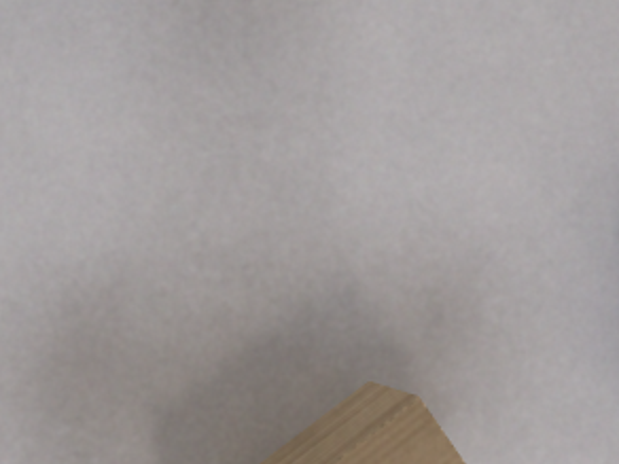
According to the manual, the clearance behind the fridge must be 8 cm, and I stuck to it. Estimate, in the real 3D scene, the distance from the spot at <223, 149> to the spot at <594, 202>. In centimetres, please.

12.1 centimeters

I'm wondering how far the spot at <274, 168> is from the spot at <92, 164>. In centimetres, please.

5.4 centimeters

